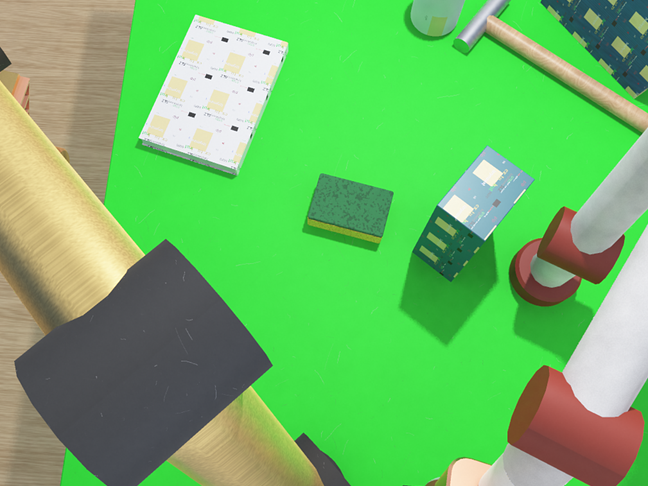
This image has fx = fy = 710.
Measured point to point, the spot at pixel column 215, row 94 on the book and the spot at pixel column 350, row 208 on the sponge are 25.1cm apart.
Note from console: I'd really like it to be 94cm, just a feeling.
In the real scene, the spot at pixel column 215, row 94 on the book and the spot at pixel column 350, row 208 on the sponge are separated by 25.1cm, point to point.
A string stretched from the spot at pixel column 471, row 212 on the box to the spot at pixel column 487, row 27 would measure 38.4cm.
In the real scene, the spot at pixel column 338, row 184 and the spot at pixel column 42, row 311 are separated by 60.1cm, point to point.
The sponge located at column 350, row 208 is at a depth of 91.7cm.
